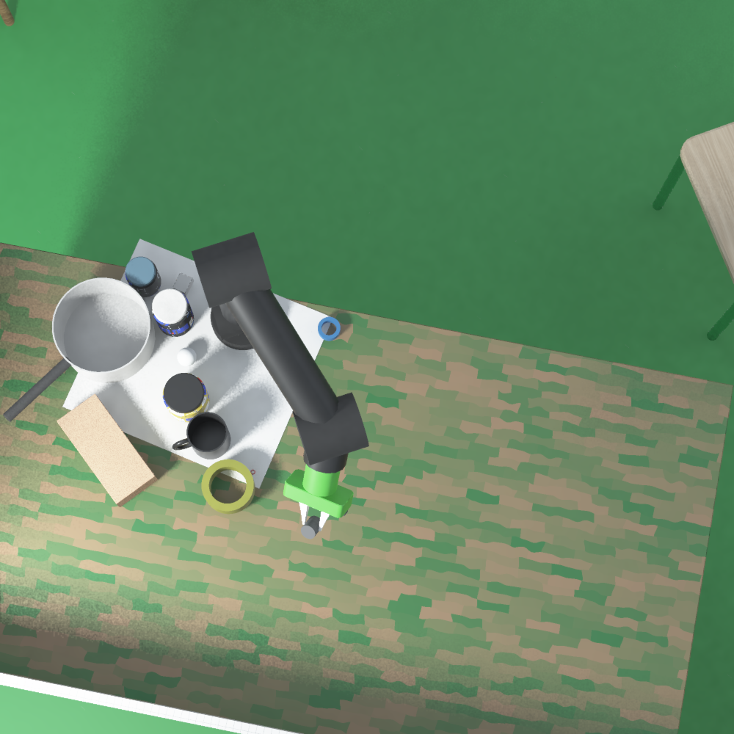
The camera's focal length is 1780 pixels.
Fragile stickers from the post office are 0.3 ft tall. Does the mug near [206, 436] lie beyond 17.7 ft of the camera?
no
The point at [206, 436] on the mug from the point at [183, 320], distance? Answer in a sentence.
They're about 0.8 ft apart.
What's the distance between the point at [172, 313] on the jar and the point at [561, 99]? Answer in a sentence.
I'd say 5.4 ft.
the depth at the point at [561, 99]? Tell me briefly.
Roughly 15.8 ft from the viewpoint.
